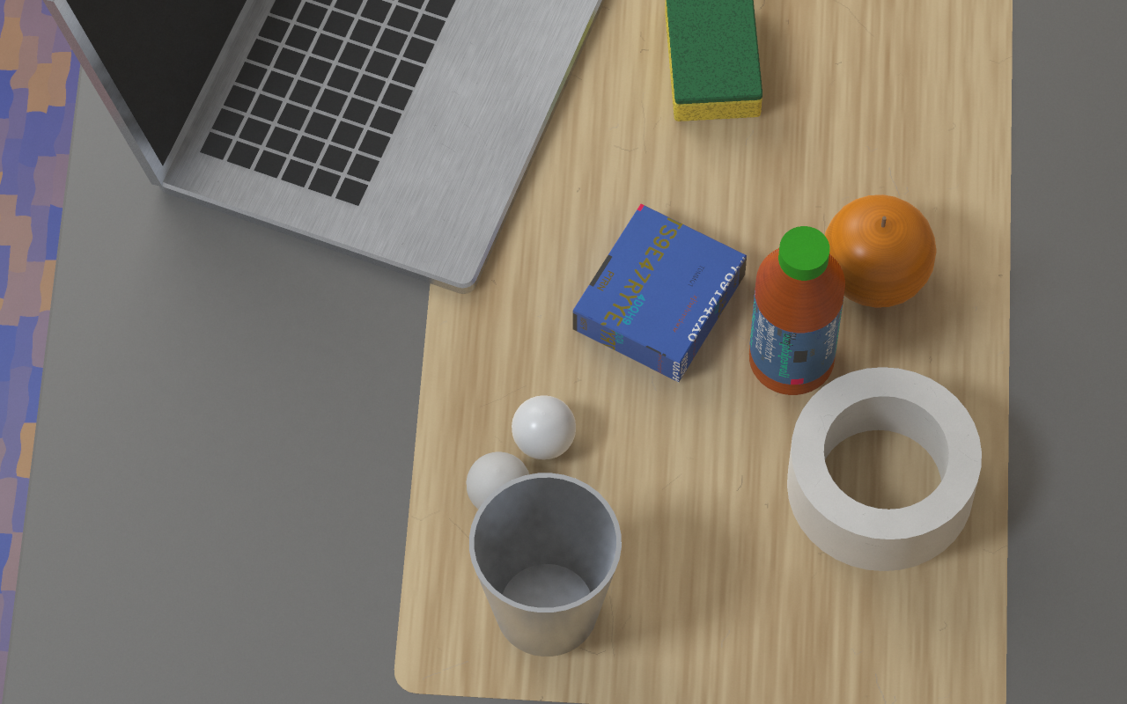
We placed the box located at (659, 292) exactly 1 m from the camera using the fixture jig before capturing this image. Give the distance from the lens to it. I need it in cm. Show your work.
Depth = 100.0 cm (as stated)
There's nothing to calculate: the depth is 100.0 cm.
